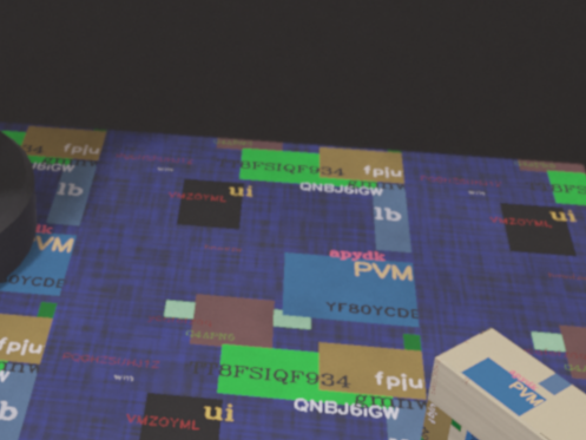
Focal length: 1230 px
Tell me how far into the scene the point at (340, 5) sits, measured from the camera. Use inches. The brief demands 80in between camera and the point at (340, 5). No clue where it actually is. About 104.6in from the camera.
